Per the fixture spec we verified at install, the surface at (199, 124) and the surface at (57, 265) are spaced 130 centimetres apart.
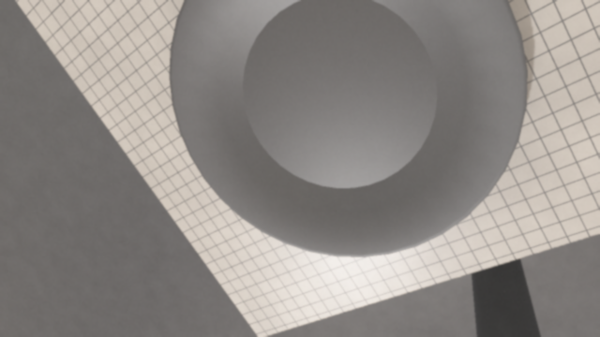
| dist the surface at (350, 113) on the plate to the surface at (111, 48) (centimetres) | 19.4 |
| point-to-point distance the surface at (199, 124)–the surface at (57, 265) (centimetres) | 130 |
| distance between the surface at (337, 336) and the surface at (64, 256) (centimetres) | 86.1 |
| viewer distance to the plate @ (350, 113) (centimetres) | 30.4 |
